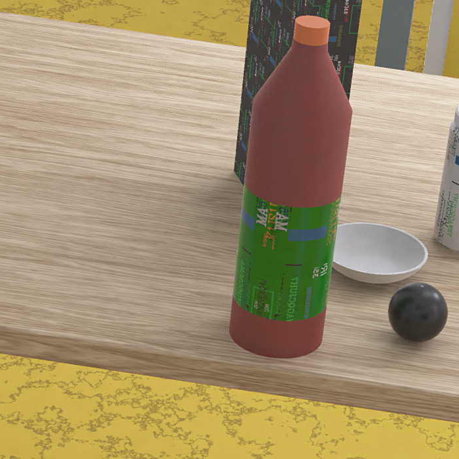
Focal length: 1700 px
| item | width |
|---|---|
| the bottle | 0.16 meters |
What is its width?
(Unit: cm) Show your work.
Actual size = 16.0 cm (given)
There's nothing to calculate: the width is 16.0 cm.
